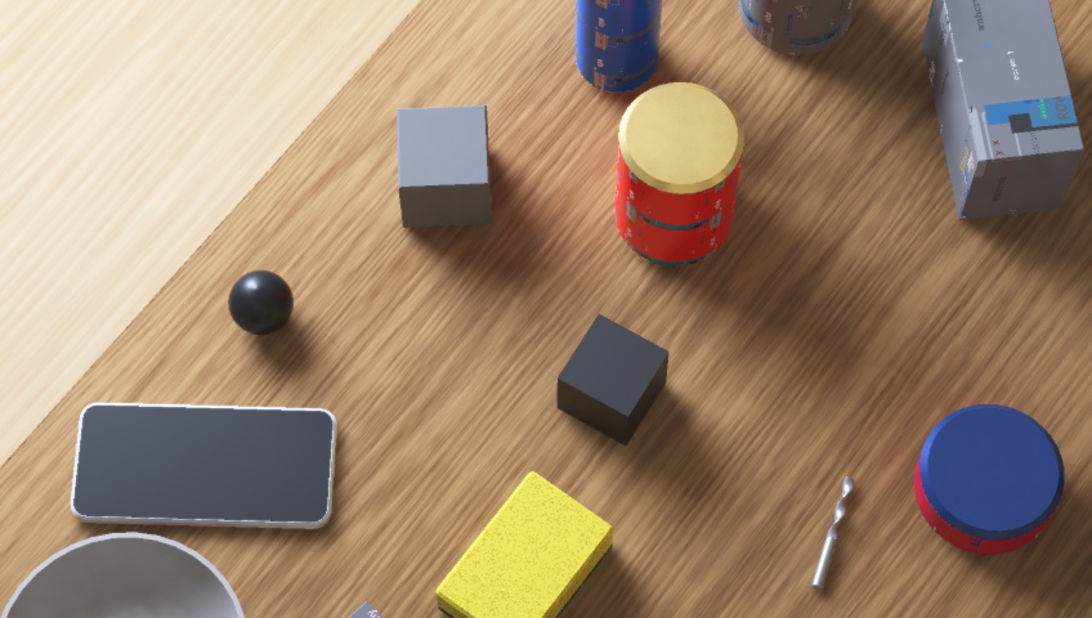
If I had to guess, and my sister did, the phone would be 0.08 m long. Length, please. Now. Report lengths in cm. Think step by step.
Depth ~ 155.9 cm
Endpoints: (74, 462), (333, 469)
Size in the image = sqrt((333 - 74)**2 + (469 - 462)**2) = 259 px
Focal length ~ 2610 px
Physical size = depth * size in the image / focal length = 155.9 * 259 / 2610 = 15.5 cm
